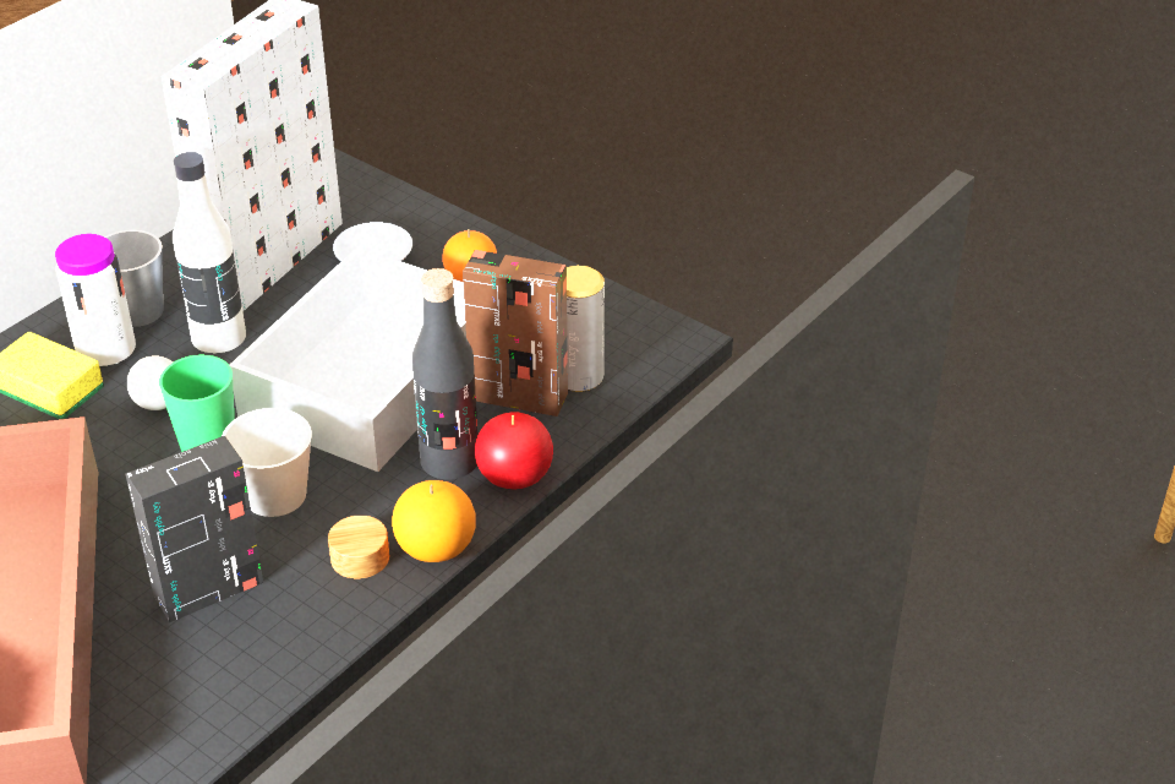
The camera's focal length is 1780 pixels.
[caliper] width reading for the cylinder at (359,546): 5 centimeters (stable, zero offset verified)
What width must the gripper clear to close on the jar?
6 centimeters

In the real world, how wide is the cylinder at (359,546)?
5 centimeters

